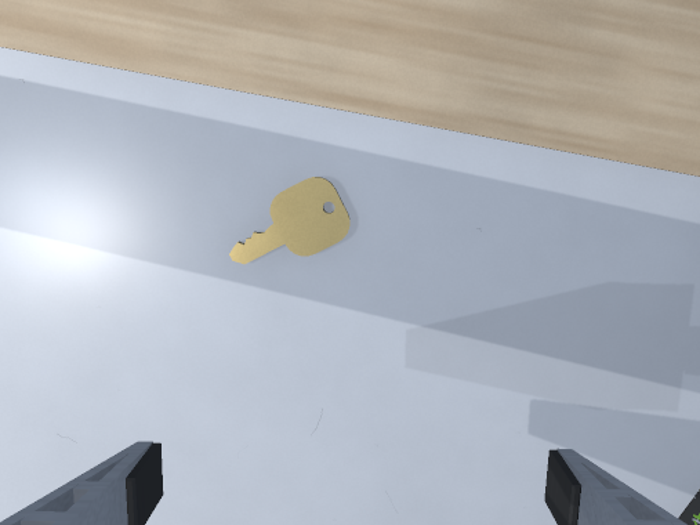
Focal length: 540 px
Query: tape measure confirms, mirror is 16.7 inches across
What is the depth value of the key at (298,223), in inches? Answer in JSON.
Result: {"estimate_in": 7.2}
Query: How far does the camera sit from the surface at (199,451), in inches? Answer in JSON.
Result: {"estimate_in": 8}
